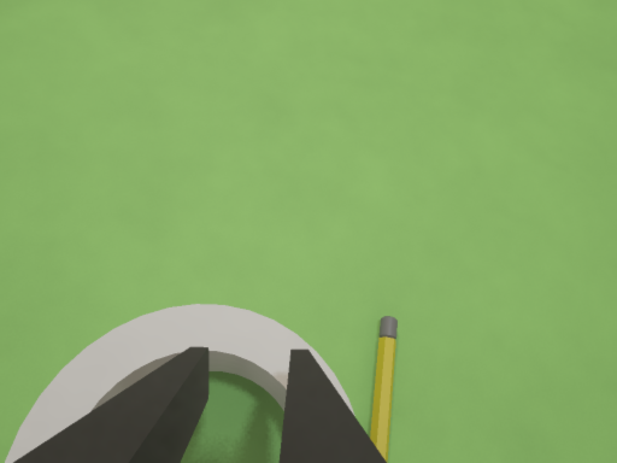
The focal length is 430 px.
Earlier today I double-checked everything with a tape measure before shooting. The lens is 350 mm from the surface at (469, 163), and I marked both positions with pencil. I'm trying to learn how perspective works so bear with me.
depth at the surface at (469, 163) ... 350 mm
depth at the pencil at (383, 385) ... 254 mm
